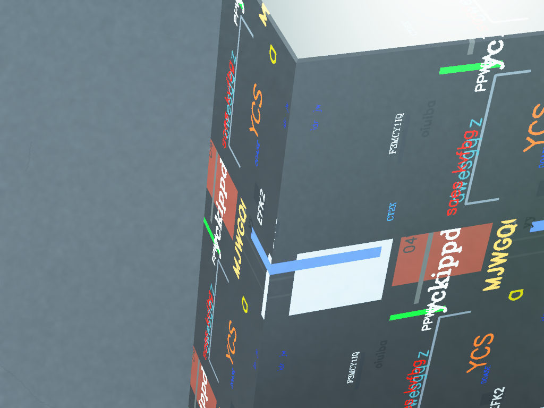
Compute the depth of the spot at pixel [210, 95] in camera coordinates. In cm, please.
76.8 centimeters

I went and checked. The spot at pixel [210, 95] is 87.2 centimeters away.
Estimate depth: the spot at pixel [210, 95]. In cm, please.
87.2 centimeters

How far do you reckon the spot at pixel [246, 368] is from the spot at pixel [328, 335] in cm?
3.5 centimeters

